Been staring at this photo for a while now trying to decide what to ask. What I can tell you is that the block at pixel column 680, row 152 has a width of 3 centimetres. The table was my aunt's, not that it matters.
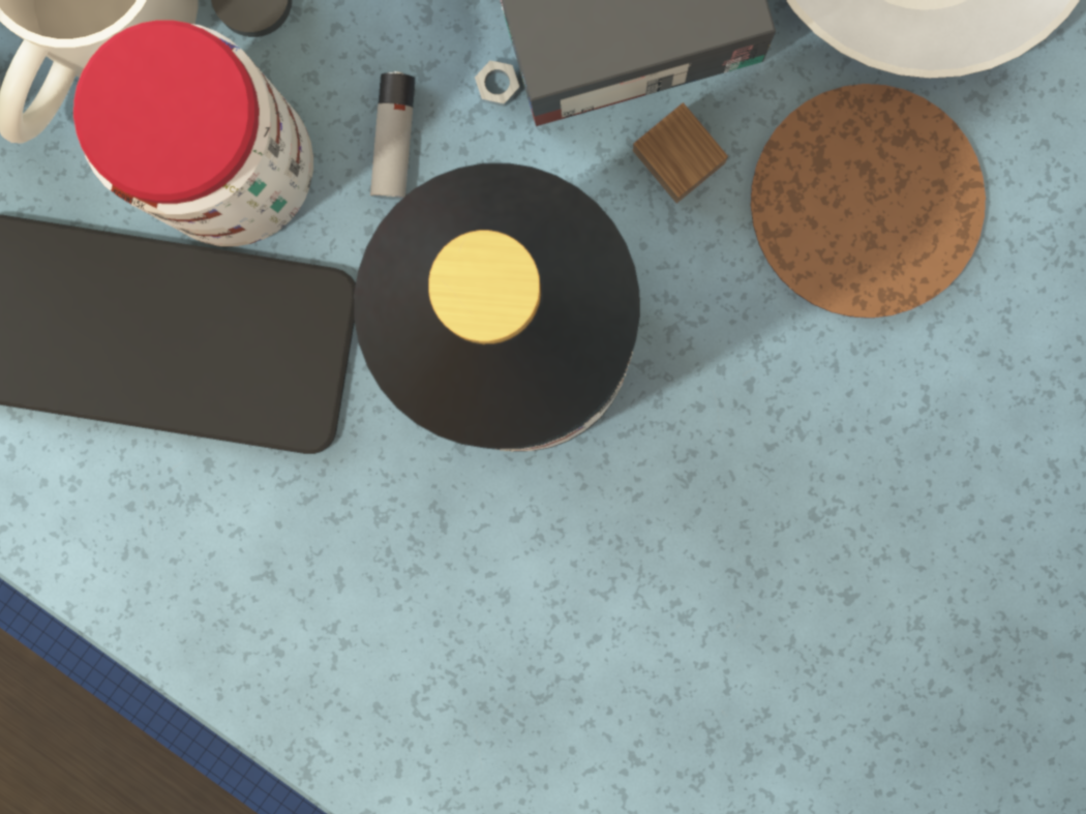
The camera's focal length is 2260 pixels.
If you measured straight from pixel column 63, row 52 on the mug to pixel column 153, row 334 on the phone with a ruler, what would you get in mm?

Straight line: 132 mm.

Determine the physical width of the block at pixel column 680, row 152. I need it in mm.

30 mm wide.

